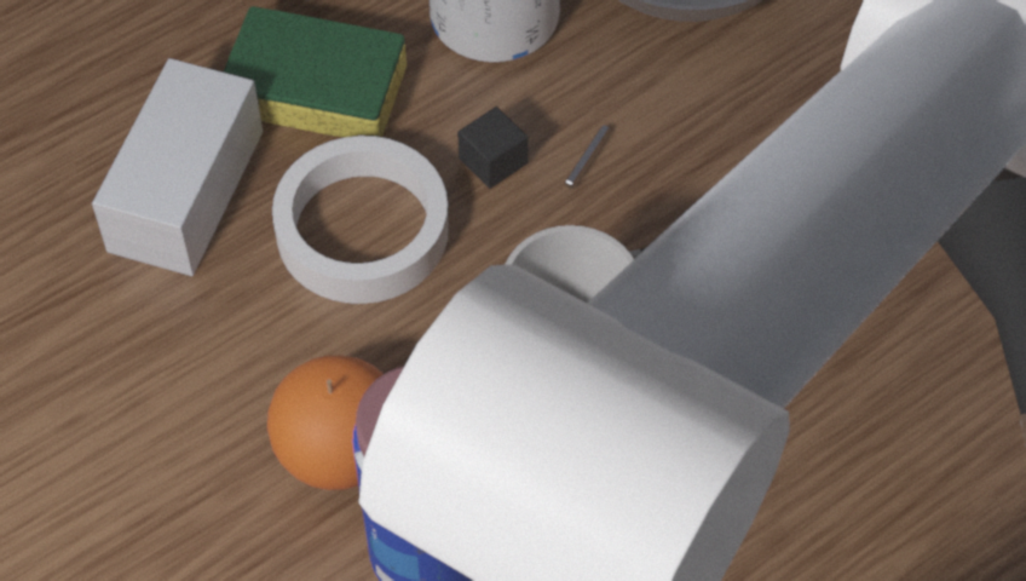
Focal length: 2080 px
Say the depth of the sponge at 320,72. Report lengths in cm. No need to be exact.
121 cm.

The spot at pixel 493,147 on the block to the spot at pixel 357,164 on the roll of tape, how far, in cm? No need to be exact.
8 cm.

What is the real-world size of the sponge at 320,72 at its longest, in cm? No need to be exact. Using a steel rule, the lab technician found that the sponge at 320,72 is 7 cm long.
7 cm.

